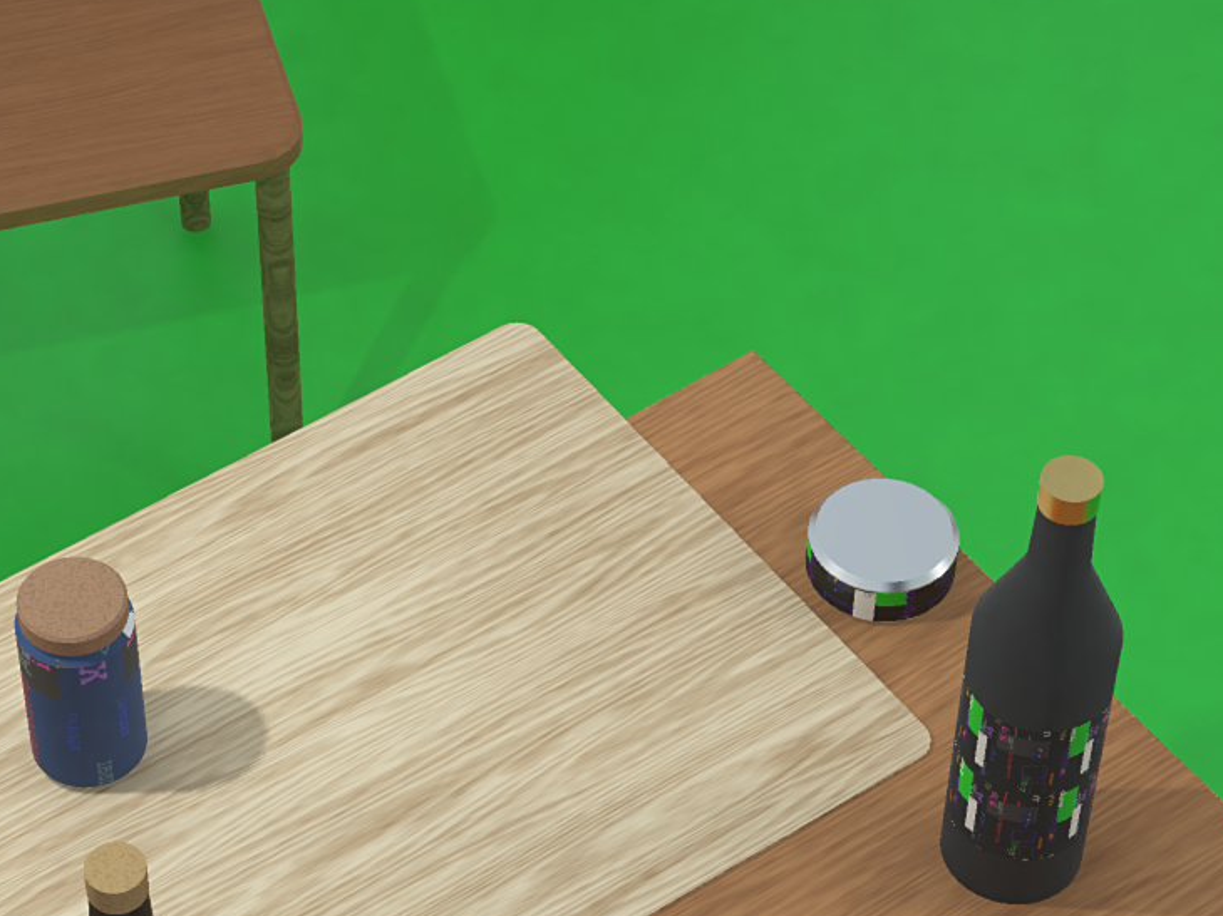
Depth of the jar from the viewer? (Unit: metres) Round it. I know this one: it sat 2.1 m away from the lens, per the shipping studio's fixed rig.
2.1 m.
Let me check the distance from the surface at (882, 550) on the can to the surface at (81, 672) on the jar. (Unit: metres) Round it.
0.5 m.
